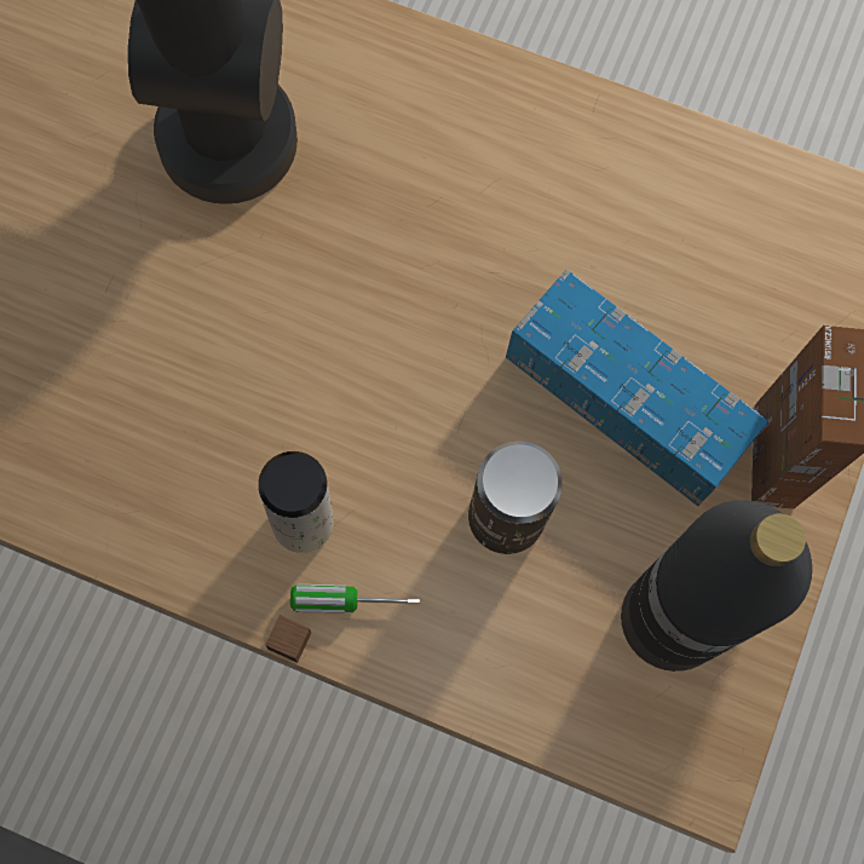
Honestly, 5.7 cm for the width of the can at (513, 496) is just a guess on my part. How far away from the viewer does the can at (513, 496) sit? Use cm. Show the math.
Actual size: about 6.2 cm
Endpoints: (477, 479), (550, 515)
Size in pixels = sqrt((550 - 477)^2 + (515 - 479)^2) = 81 px
Focal length: about 1300 px
Distance = focal length * actual size / size in pixels = 1300 * 6.2 / 81 = 99.5 cm
